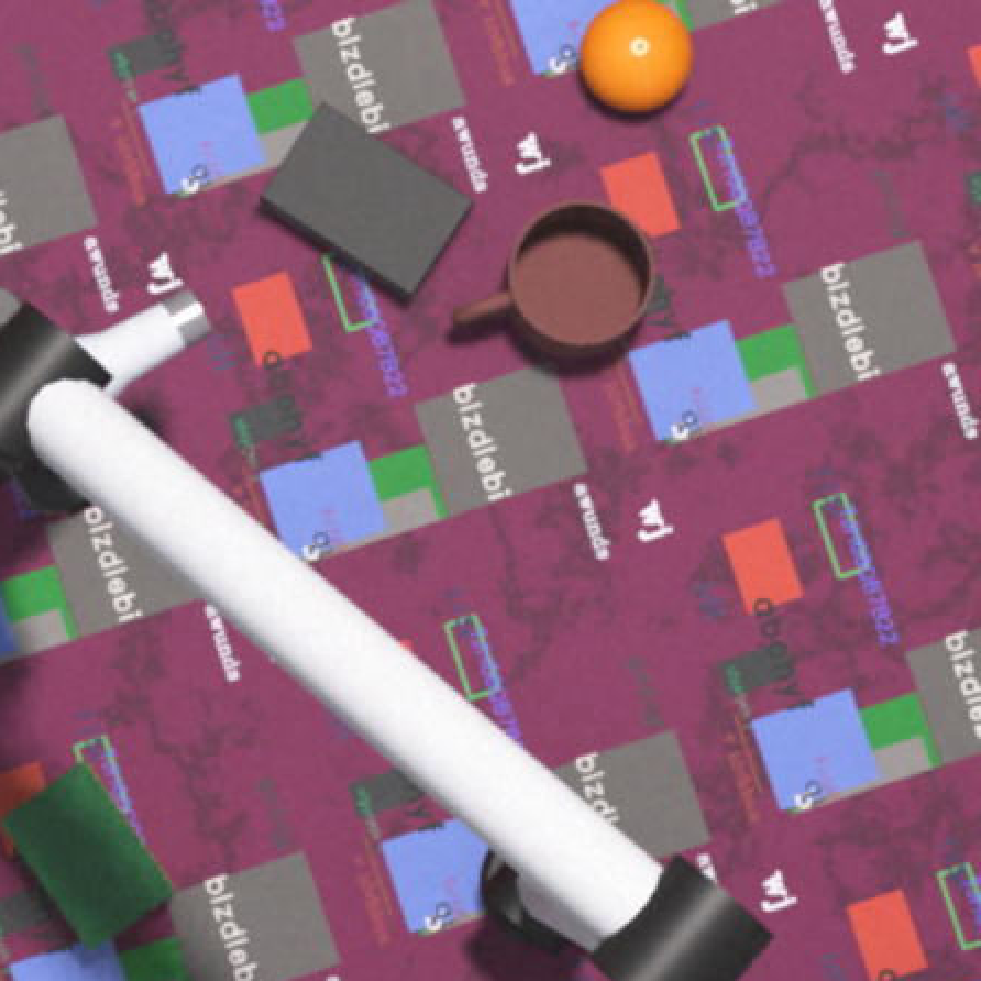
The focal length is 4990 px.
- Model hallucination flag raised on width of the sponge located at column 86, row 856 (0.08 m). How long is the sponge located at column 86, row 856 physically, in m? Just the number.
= 0.09
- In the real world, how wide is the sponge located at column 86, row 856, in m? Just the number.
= 0.06
